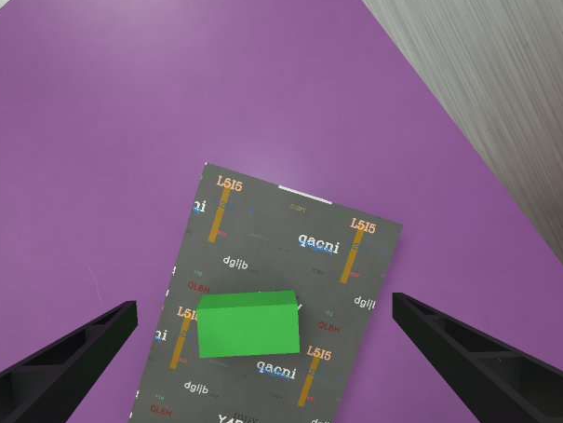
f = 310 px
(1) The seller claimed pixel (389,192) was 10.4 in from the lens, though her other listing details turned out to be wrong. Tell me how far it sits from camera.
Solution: 7.7 in
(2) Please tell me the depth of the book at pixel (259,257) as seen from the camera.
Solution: 7.1 in
